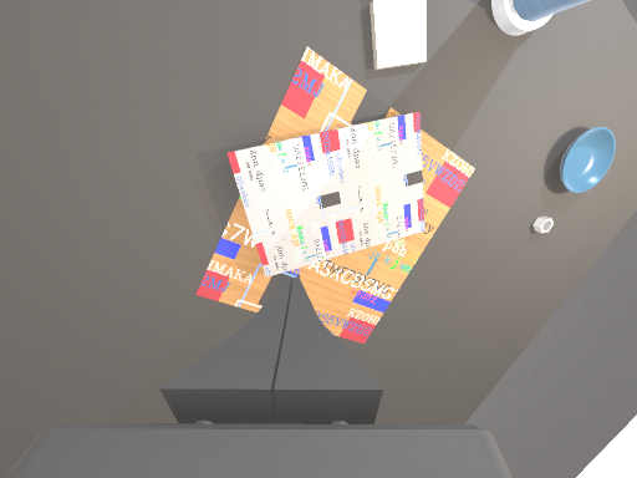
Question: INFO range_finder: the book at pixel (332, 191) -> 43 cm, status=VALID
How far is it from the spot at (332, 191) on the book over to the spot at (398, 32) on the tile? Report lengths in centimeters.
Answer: 24.4

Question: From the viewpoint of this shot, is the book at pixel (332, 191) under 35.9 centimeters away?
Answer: no

